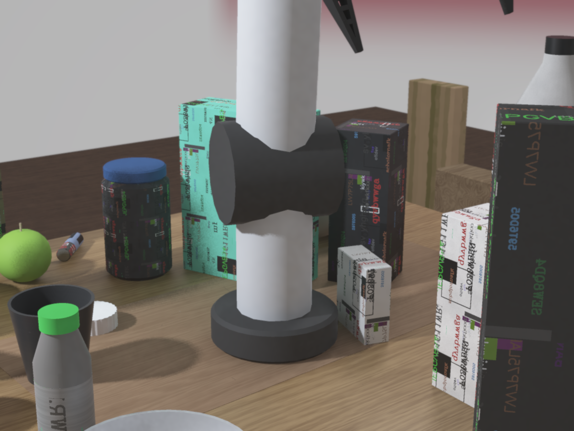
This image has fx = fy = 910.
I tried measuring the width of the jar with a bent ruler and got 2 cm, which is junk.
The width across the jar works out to 8 cm.
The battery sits 118 cm from the camera.
